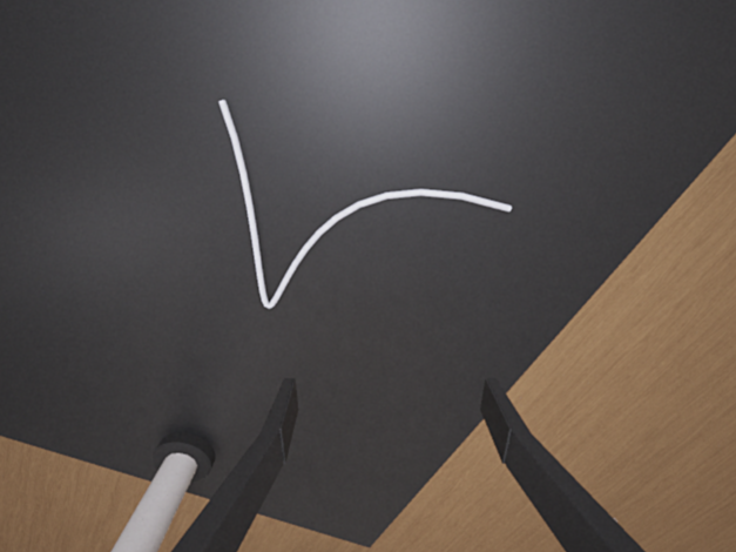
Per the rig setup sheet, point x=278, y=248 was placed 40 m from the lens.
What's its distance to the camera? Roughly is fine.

That 40 m doesn't fit this picture. I'd estimate 40 cm.

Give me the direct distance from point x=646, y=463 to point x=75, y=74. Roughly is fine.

248 cm

